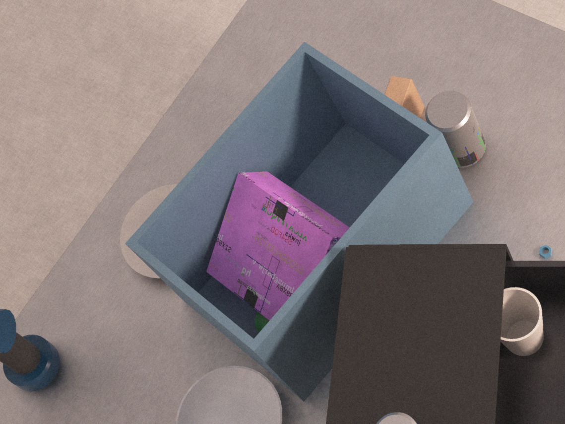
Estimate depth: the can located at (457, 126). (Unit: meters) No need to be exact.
~2 m
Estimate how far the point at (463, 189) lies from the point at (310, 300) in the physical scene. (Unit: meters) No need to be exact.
~0.3 m
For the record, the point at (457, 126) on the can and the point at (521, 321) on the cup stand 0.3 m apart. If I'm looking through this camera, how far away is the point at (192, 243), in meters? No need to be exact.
~2 m
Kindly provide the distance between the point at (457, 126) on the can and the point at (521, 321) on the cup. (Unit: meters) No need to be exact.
0.3 m
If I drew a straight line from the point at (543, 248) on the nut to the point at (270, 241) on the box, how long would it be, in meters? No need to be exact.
~0.4 m
